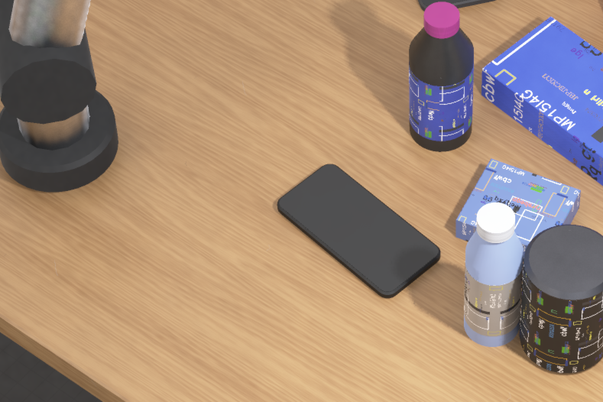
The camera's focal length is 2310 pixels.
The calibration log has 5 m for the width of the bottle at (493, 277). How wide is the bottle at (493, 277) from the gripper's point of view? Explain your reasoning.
5 m can't be right, so I'll go by the picture.
Depth: about 183.4 cm
Edges: (464, 273), (522, 276)
Size in the image = sqrt((522 - 464)^2 + (276 - 273)^2) = 58 px
Actual size = depth * size in the image / focal length = 183.4 * 58 / 2310 = 4.6 cm
